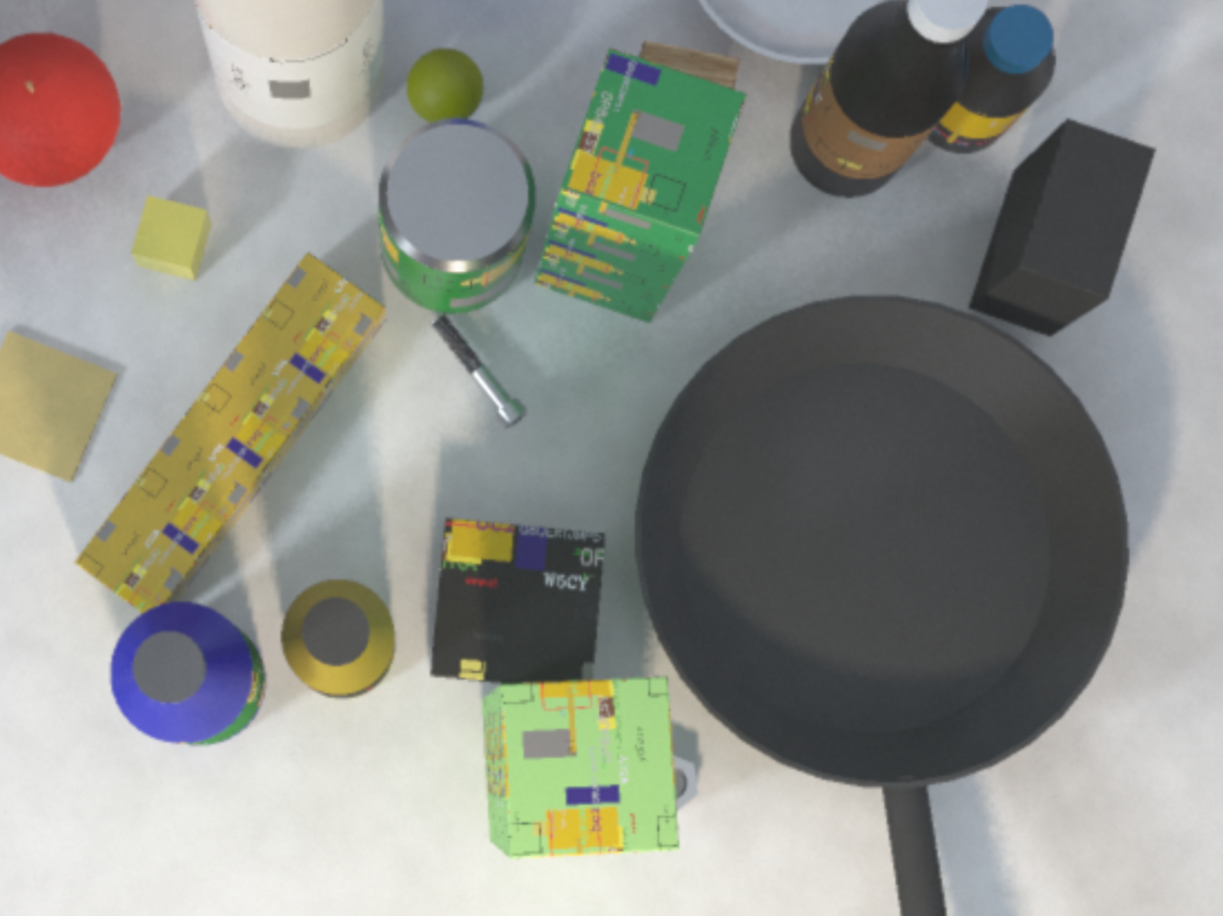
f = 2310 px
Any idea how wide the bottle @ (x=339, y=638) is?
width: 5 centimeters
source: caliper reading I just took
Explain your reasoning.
Real size = 5.0 cm (given)
Answer: 5.0 cm
